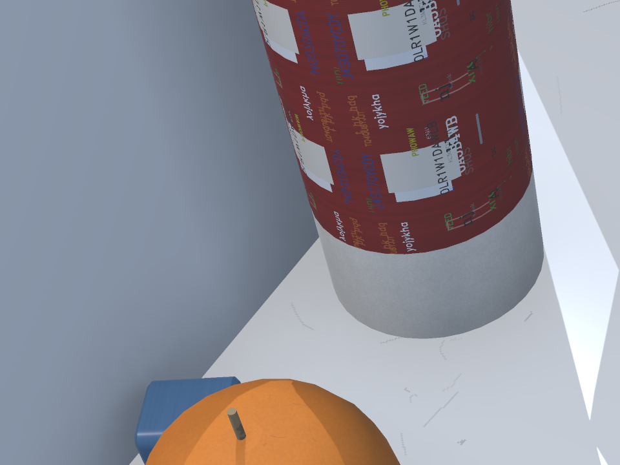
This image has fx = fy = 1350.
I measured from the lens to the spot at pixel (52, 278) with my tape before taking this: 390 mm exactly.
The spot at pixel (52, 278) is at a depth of 390 mm.
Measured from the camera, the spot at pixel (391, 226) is 421 mm away.
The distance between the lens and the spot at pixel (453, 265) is 432 mm.
